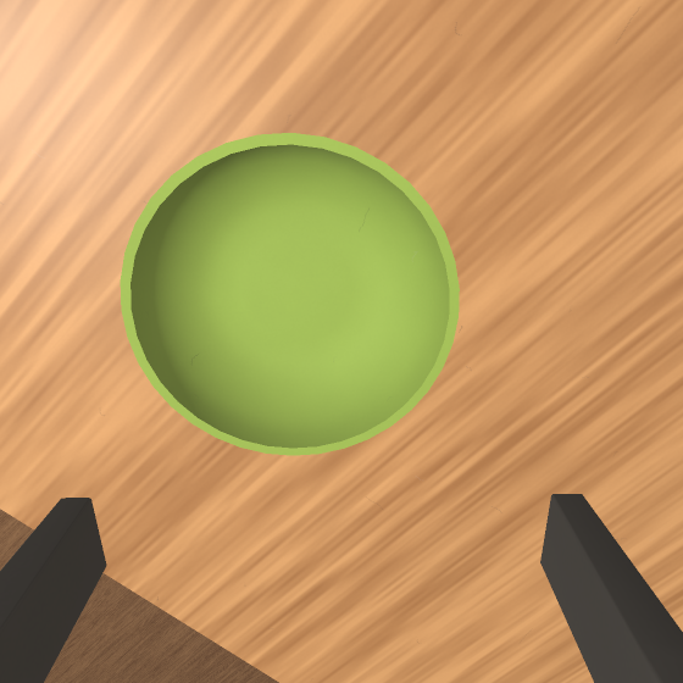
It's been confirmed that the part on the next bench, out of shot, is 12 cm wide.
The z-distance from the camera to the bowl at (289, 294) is 19 cm.
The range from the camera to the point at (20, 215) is 18 cm.
